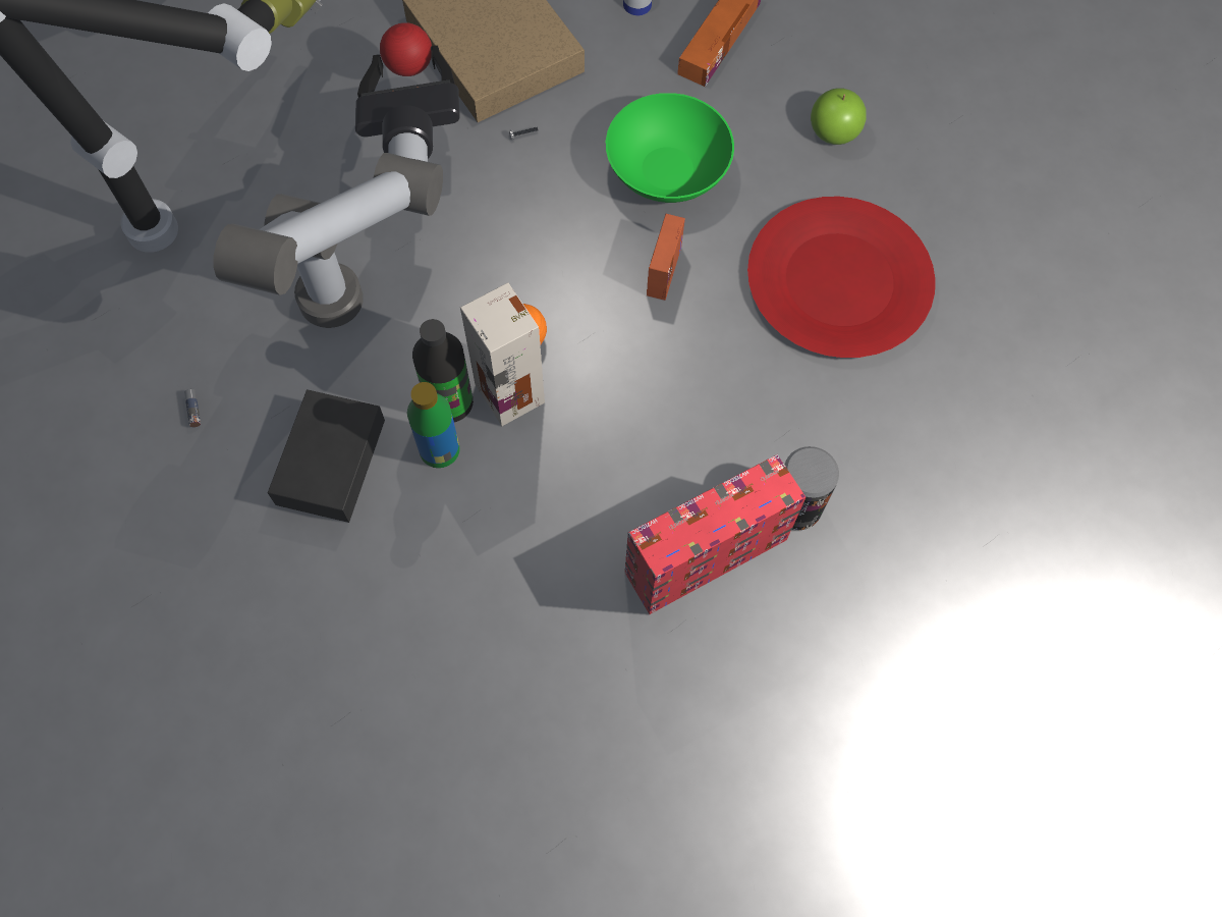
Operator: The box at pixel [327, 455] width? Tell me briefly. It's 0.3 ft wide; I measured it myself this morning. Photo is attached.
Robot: 0.3 ft wide.
